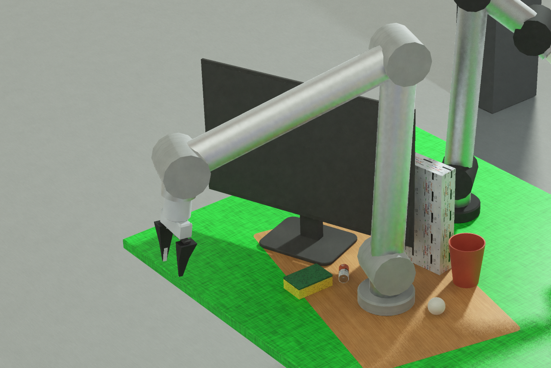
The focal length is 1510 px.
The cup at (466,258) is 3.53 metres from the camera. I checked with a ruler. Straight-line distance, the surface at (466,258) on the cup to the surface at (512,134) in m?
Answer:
2.15 metres.
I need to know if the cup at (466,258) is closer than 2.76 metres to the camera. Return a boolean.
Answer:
False
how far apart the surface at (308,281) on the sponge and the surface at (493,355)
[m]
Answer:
0.49 metres.
